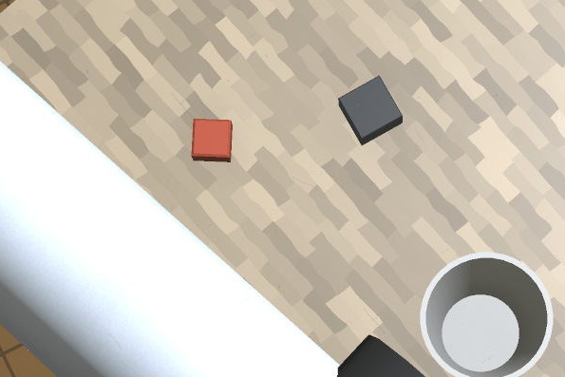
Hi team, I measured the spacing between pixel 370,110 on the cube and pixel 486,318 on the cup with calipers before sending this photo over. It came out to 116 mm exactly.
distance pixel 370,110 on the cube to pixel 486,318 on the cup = 116 mm
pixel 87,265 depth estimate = 850 mm
